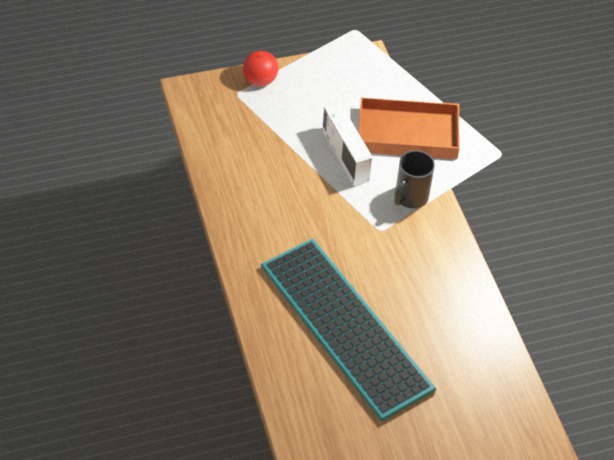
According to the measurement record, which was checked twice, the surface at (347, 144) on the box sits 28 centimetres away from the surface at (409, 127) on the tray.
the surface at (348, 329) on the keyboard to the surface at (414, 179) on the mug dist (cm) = 49
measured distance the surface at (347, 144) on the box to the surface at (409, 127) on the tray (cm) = 28
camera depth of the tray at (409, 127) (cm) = 384
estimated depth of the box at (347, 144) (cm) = 365
